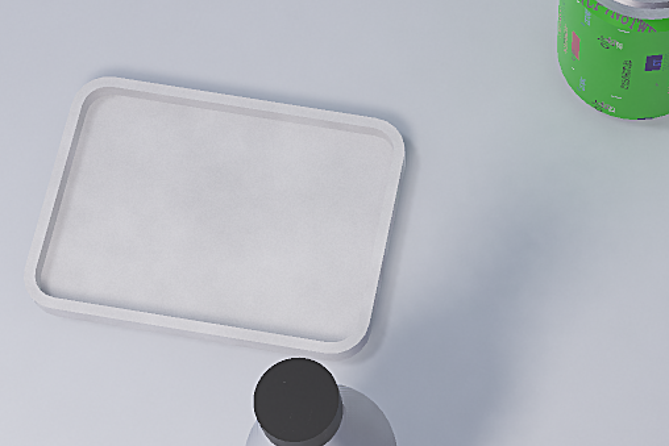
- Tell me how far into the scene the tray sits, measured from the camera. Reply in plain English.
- I'd say 37.7 inches.
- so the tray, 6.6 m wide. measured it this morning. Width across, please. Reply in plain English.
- 6.6 m can't be right. It looks like about 6.6 inches.
